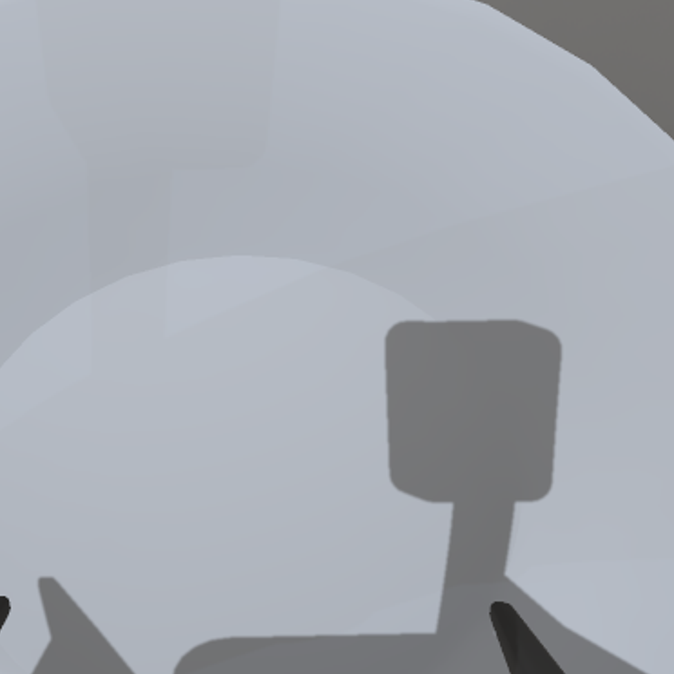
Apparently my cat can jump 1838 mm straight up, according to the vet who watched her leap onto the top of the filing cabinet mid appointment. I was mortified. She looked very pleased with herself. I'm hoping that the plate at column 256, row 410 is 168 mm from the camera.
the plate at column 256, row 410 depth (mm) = 145
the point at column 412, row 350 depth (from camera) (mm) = 146
